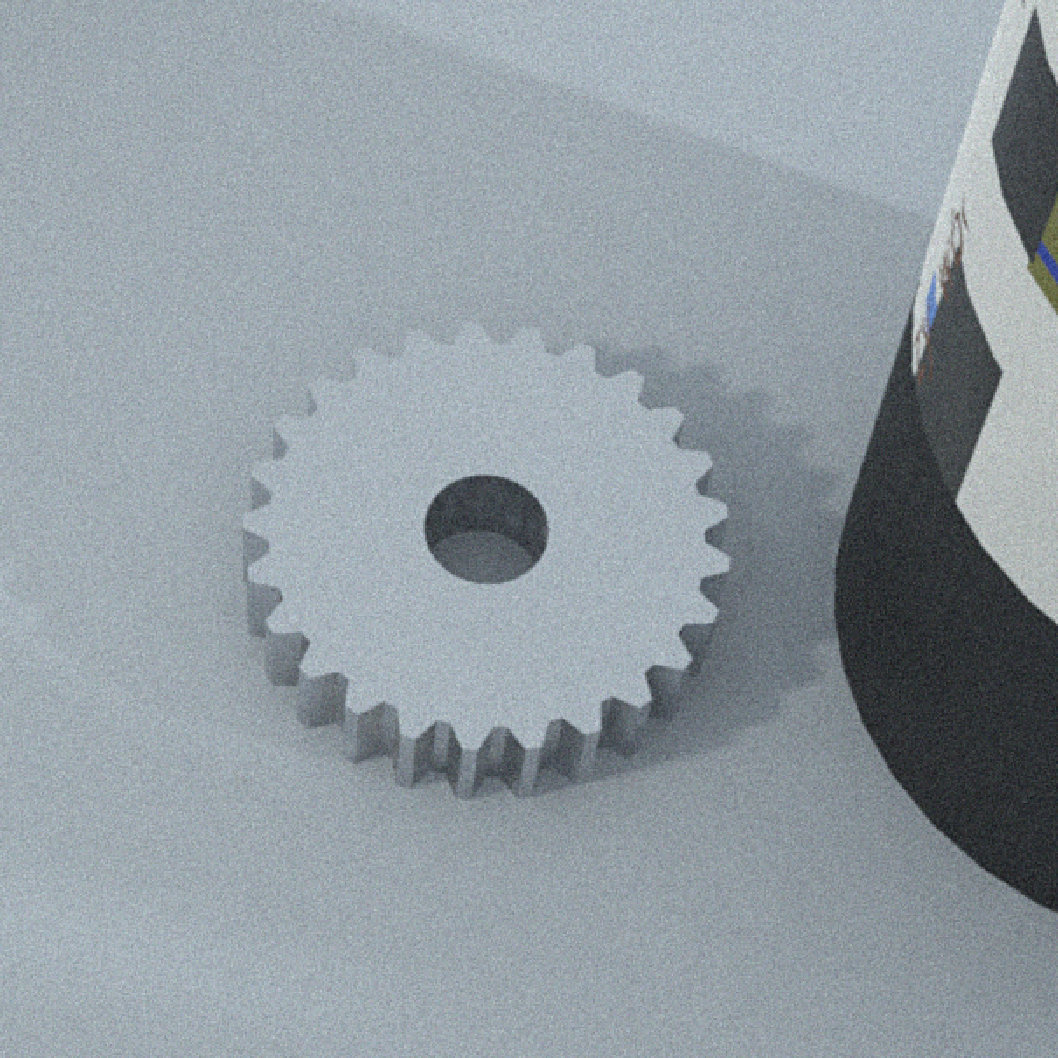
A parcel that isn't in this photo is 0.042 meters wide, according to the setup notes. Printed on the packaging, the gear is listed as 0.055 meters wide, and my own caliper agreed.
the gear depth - 0.383 meters
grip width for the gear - 0.055 meters
